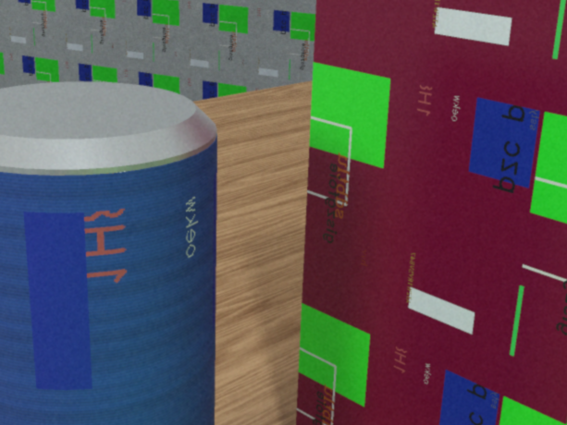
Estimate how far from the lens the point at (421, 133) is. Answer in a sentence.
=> Along the camera's viewing axis, the point at (421, 133) is 209mm out.
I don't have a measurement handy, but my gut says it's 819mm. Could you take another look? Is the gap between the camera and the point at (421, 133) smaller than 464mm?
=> Yes.
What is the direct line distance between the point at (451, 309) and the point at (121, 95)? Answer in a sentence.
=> The point at (451, 309) and the point at (121, 95) are 96mm apart.
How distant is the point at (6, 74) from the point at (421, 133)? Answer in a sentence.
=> The direct distance between the point at (421, 133) and the point at (6, 74) works out to 3219mm.
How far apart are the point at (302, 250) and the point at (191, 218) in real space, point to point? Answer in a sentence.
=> Taking depth into account, the point at (302, 250) and the point at (191, 218) are 289mm apart.
